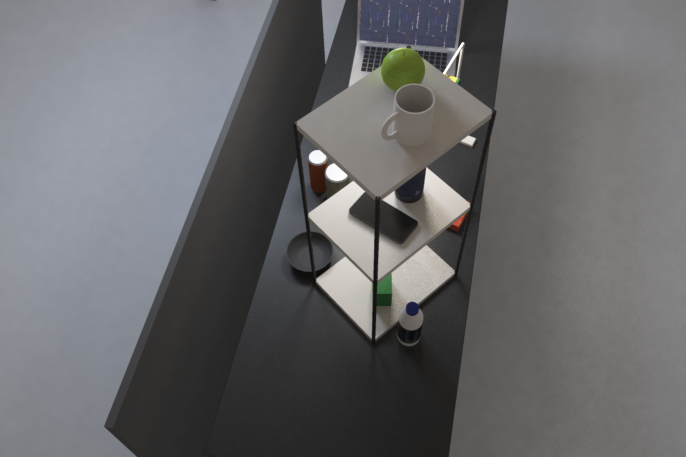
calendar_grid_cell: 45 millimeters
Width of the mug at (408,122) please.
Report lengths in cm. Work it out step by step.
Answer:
Depth: about 118.0 cm
Opposite edges: (393, 109), (432, 119)
Span in the image = sqrt((432 - 393)^2 + (119 - 109)^2) = 40 px
Focal length: about 690 px
Physical span = depth * span in the image / focal length = 118.0 * 40 / 690 = 6.8 cm
